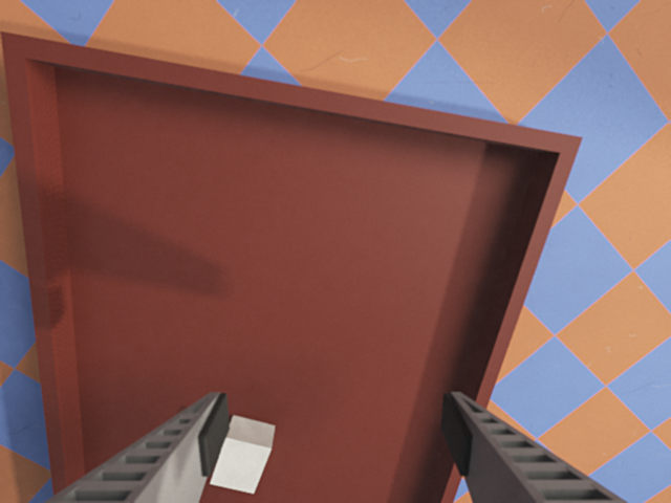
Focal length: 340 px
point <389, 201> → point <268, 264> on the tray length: 50 mm
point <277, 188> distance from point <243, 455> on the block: 109 mm
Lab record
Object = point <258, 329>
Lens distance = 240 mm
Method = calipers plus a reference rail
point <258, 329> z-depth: 240 mm
